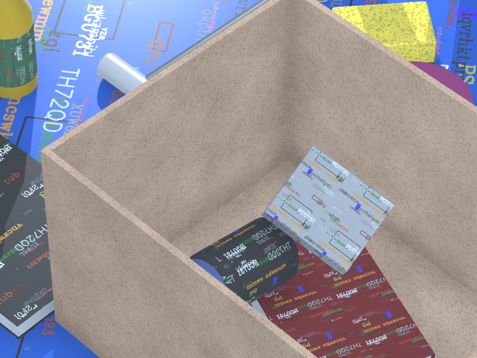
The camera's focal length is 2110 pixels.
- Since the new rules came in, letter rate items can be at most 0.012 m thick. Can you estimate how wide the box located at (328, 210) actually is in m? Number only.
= 0.09
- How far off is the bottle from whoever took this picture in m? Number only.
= 2.05
